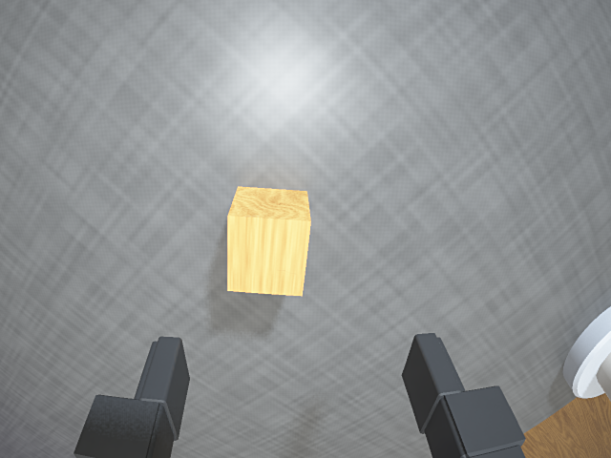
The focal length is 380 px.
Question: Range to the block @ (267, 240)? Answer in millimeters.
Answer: 143 mm

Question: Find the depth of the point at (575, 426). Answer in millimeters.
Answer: 1725 mm

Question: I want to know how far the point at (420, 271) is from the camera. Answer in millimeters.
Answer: 190 mm

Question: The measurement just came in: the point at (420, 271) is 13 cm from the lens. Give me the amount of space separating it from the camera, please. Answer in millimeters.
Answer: 130 mm

